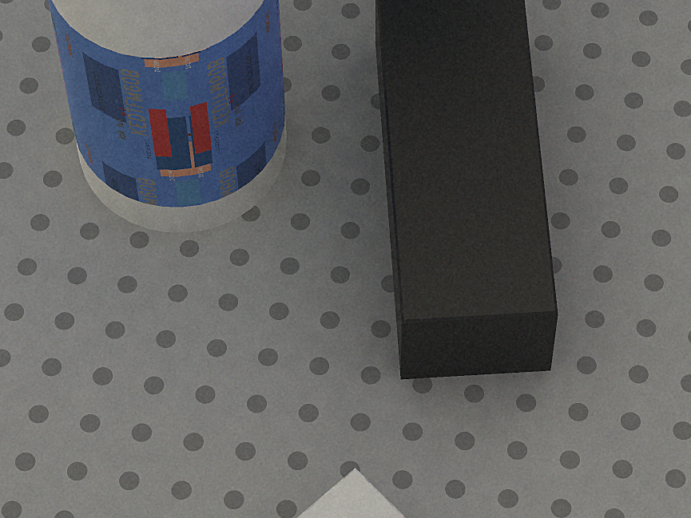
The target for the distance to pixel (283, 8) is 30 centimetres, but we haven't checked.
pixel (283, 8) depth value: 80 centimetres
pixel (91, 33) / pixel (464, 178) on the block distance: 11 centimetres
